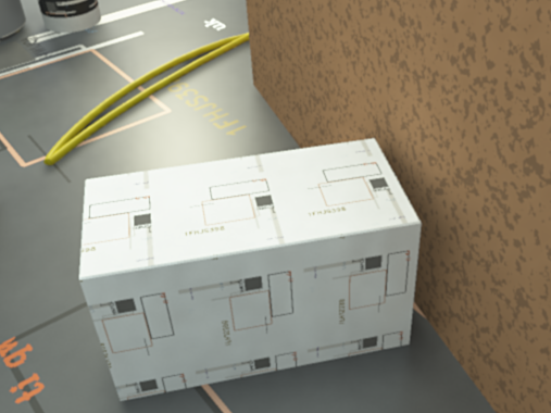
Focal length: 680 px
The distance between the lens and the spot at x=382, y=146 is 360 mm.
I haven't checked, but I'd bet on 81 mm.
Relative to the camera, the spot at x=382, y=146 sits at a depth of 360 mm.
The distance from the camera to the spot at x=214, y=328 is 315 mm.
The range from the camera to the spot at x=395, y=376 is 334 mm.
